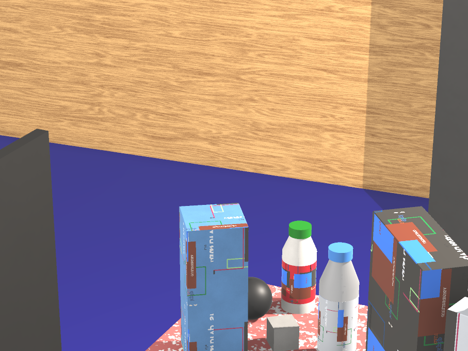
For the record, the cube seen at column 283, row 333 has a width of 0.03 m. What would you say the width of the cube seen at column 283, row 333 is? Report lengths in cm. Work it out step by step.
Real size = 3.0 cm (from the question)
Answer: 3.0 cm
